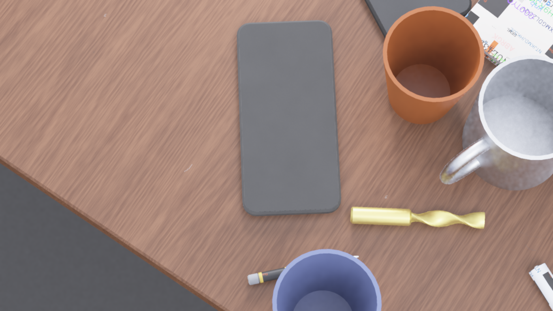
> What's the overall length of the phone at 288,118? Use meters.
Around 0.158 meters.
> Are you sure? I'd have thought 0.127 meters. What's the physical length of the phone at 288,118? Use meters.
Around 0.158 meters.
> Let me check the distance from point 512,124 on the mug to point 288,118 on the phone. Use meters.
Around 0.176 meters.
